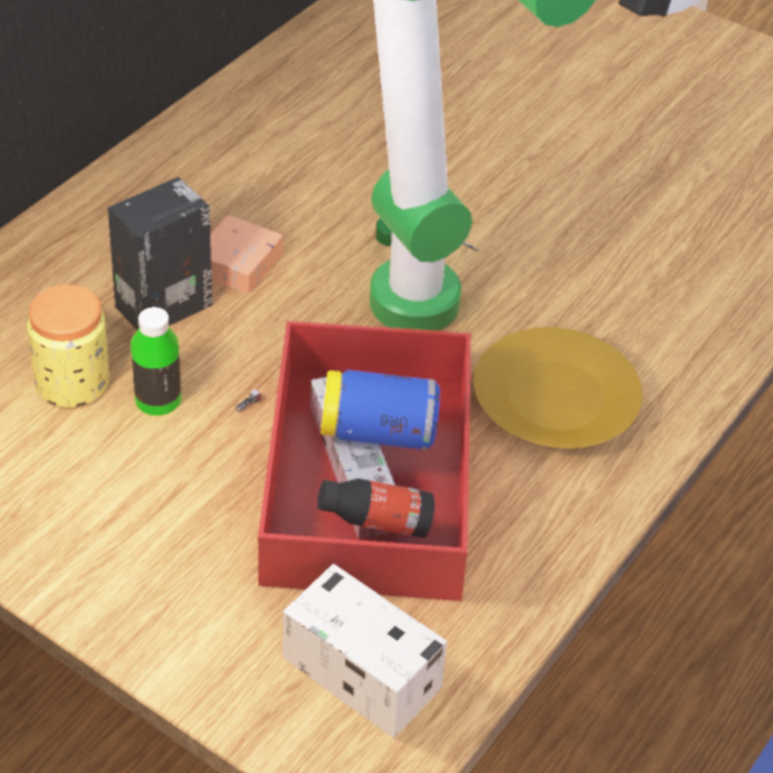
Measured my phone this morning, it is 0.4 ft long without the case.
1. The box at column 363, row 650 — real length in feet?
0.5 ft
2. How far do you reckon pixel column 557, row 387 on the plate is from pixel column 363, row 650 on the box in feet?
1.5 ft
